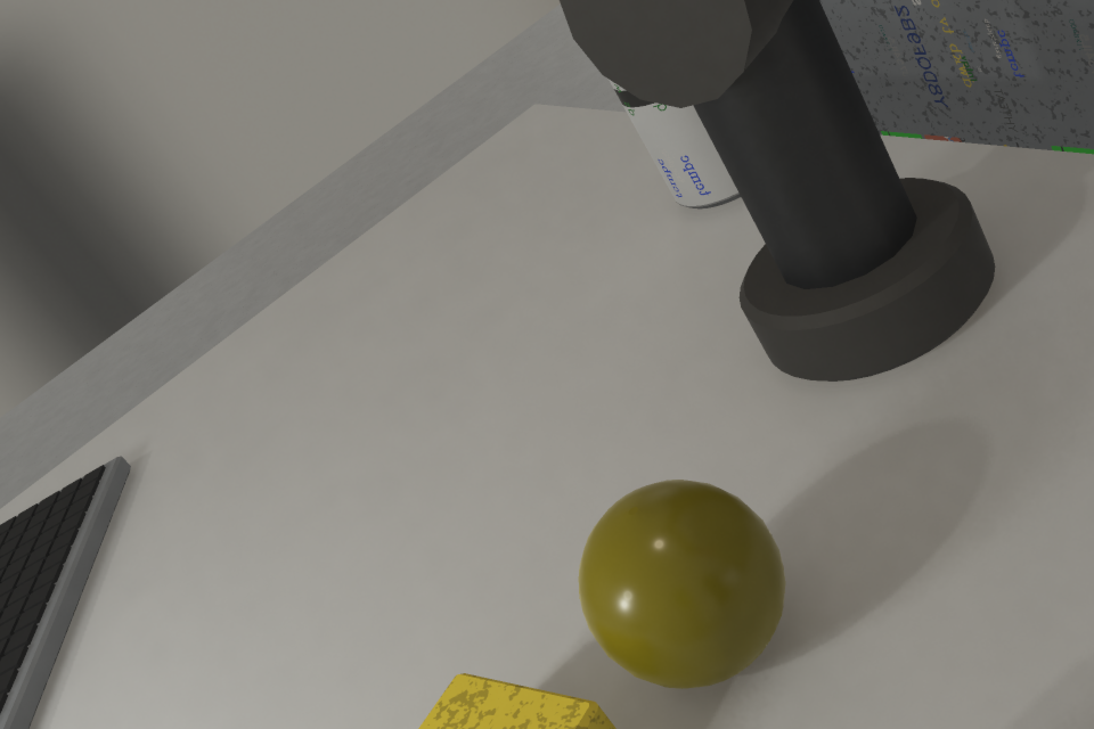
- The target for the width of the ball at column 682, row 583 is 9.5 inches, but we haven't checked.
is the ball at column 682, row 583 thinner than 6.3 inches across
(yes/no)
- yes
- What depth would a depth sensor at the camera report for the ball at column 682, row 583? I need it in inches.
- 14.1 inches
